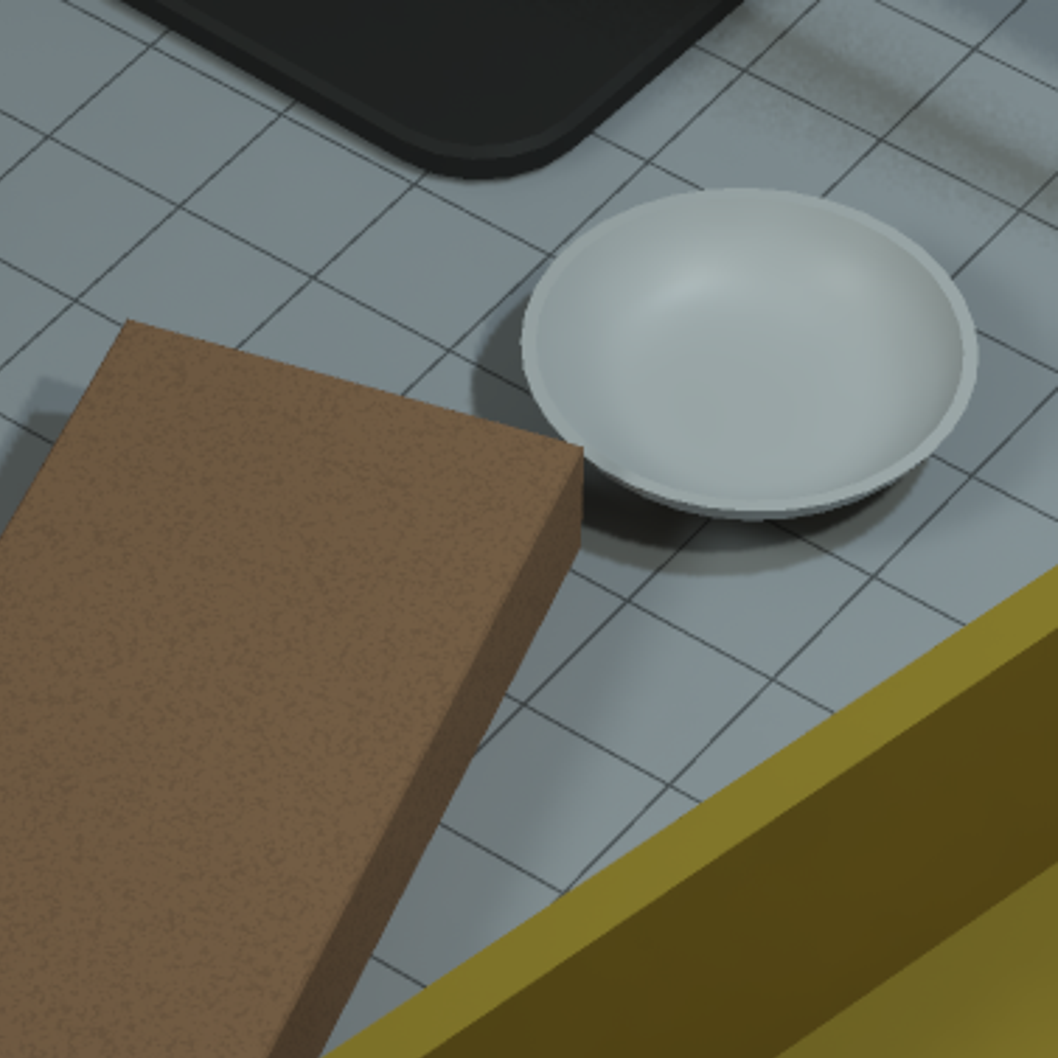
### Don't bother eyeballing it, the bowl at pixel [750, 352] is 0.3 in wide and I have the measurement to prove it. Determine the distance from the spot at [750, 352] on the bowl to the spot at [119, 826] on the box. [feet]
0.7 feet.

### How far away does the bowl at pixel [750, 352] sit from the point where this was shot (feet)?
5.3 feet.

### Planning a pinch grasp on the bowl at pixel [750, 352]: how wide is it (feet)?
Roughly 0.3 feet. The 0.3 in figure must have the wrong number or unit.

